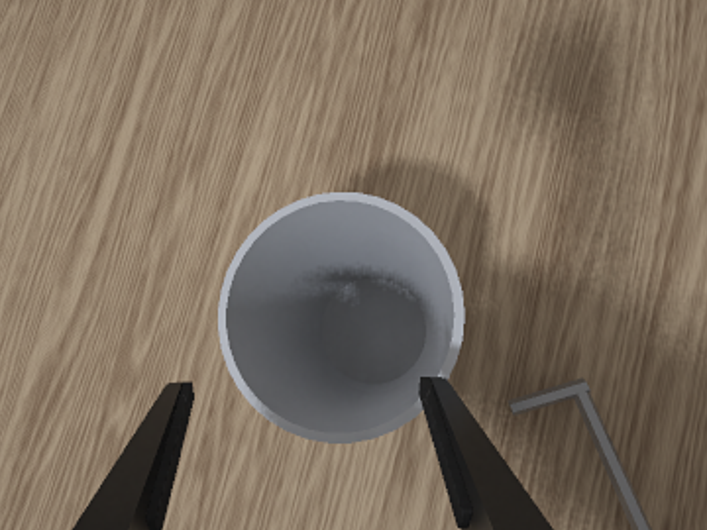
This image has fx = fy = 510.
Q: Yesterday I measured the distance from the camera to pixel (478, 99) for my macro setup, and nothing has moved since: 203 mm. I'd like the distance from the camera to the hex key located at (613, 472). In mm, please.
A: 168 mm
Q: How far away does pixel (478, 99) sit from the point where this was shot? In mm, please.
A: 203 mm
